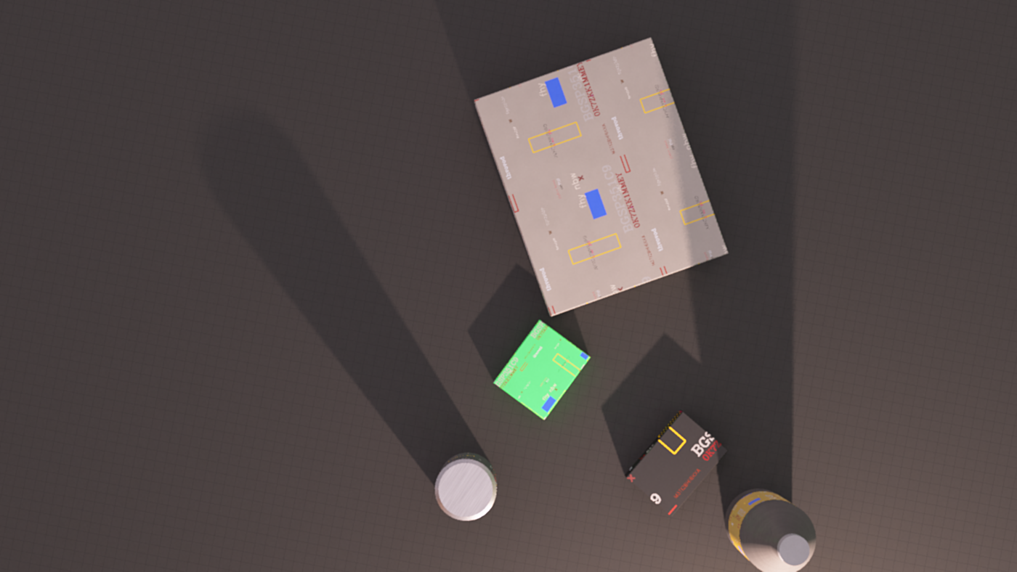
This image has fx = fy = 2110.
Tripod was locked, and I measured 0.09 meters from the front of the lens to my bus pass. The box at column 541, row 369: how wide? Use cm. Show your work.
Distance: about 235.4 cm
Edge pixels: (516, 351), (566, 387)
Apparent size = sqrt((566 - 516)^2 + (387 - 351)^2) = 62 px
Real size = distance * apparent size / focal length = 235.4 * 62 / 2110 = 6.9 cm
